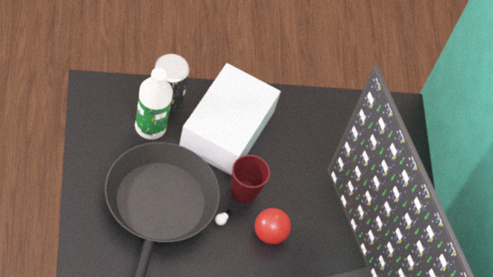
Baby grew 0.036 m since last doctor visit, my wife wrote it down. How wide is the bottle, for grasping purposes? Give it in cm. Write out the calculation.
Depth ≈ 225.2 cm
Edges: (138, 101), (170, 105)
Apparent span = √((170 − 138)² + (105 − 101)²) = 32 px
Focal length ≈ 1080 px
Actual span = depth × apparent span ÷ focal length = 225.2 × 32 ÷ 1080 = 6.7 cm
